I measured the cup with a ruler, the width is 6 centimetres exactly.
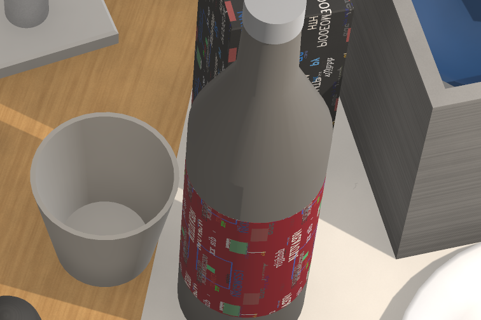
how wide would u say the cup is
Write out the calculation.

Real span = 6.0 cm (from the question)
So the width is 6.0 cm.
